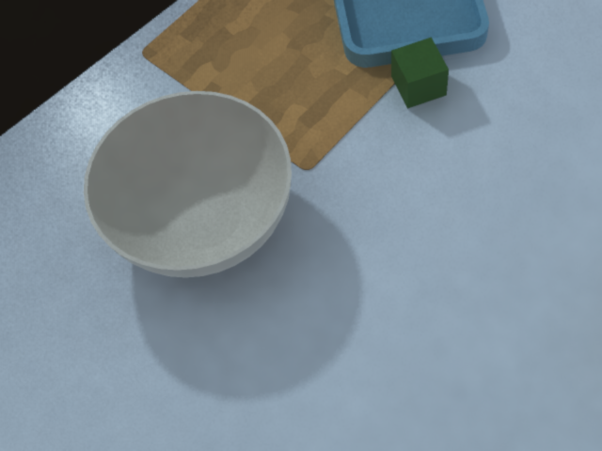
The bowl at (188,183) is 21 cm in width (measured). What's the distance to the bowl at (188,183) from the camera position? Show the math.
Real size ≈ 21.0 cm (from the question)
Edges: (84, 184), (290, 184)
Apparent size = 290 − 84 = 206 px
Focal length ≈ 930 px
Depth = focal length × real size / apparent size = 930 × 21.0 / 206 = 94.8 cm
